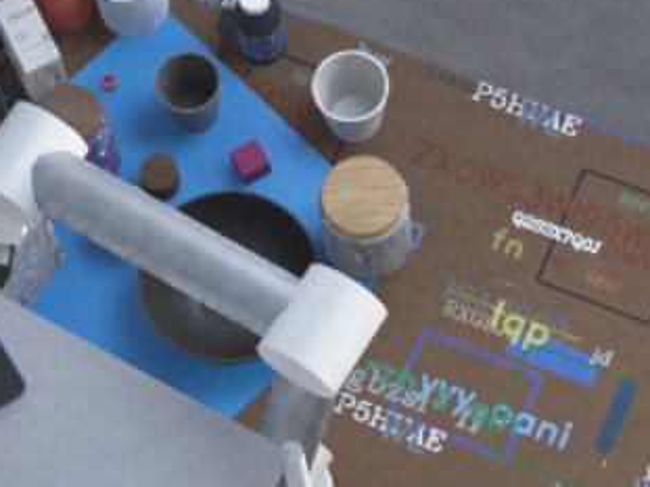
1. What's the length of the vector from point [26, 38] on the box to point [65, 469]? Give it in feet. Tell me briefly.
Straight-line distance, point [26, 38] on the box to point [65, 469]: 2.3 feet.
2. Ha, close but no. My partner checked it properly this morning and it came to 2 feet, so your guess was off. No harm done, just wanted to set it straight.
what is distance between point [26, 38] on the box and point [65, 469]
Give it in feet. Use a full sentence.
The direct distance between point [26, 38] on the box and point [65, 469] works out to 2 feet.
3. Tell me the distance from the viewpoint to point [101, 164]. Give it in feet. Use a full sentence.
The range from the camera to point [101, 164] is 9.1 feet.
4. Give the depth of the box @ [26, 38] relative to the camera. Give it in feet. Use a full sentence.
The distance from the camera to the box @ [26, 38] is 8.9 feet.
